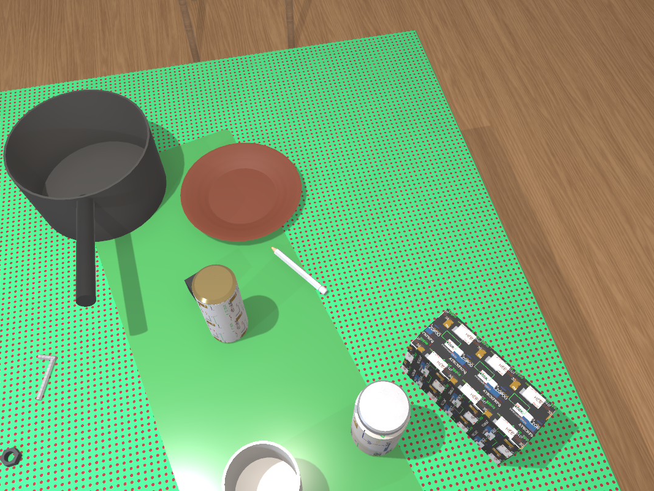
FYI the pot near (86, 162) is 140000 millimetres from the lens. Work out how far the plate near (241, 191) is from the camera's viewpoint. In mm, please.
904 millimetres
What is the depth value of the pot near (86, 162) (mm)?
About 931 millimetres, going by the photo. Is 140000 millimetres a typo?
